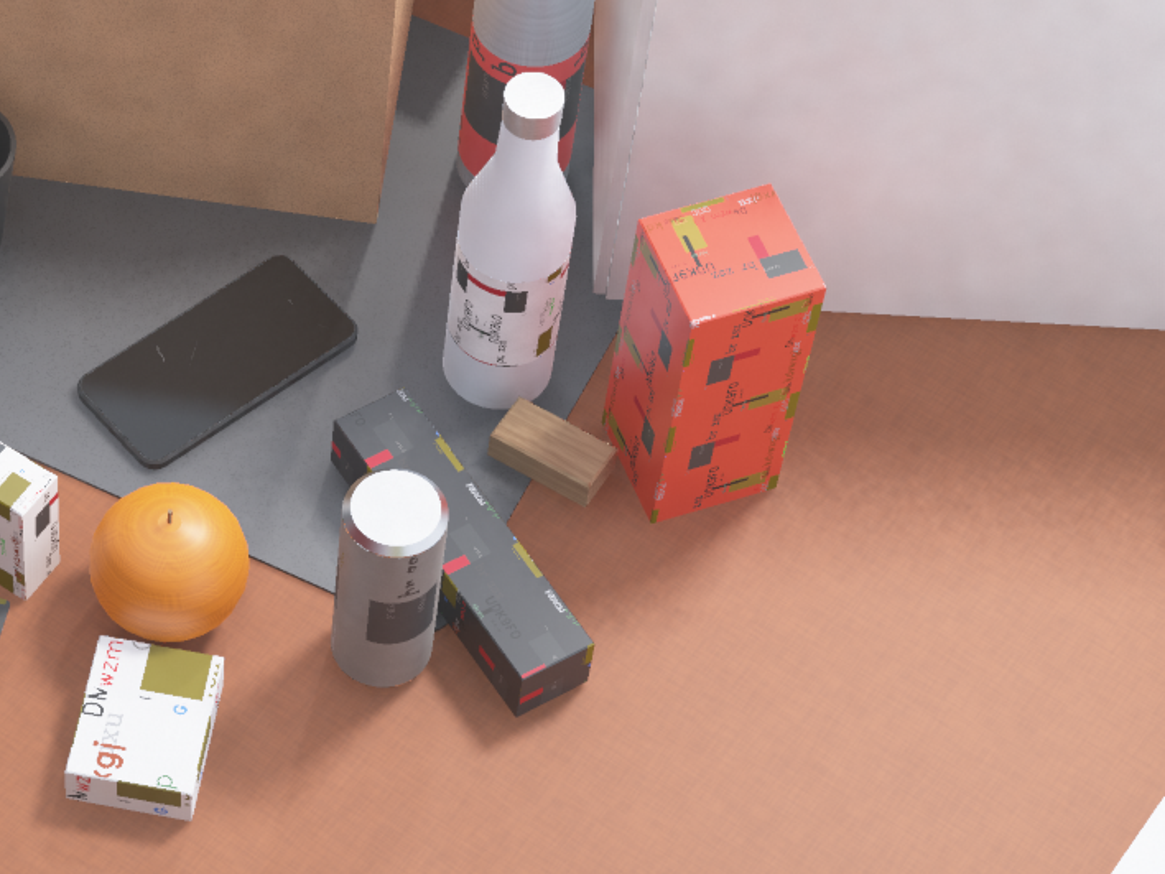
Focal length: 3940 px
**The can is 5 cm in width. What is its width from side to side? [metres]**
0.05 metres

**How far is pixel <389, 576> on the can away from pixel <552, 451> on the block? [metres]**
0.18 metres

